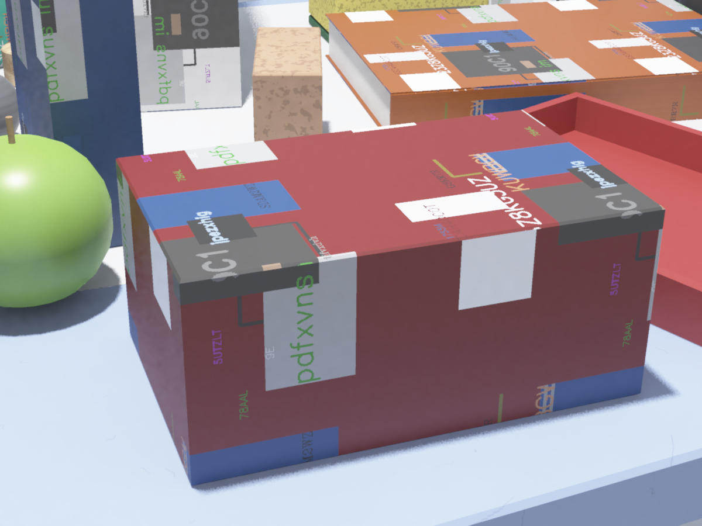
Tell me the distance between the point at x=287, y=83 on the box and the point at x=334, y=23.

0.192 m.

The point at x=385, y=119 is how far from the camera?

0.647 m.

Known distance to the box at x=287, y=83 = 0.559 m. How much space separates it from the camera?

0.559 m.

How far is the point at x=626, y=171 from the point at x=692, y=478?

0.231 m.

